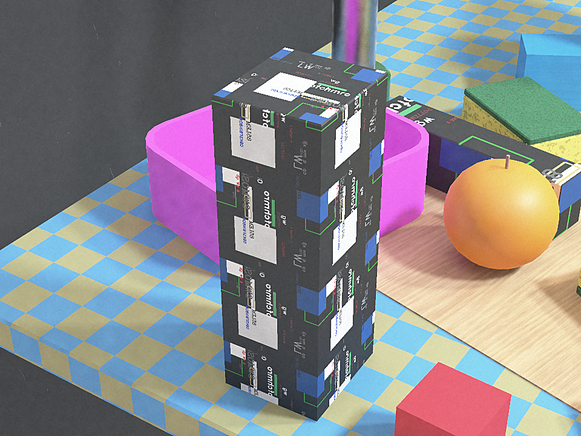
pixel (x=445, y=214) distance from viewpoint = 727 mm
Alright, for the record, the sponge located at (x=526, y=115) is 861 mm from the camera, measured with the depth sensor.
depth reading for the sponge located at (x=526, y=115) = 861 mm
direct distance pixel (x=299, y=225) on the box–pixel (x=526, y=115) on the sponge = 388 mm
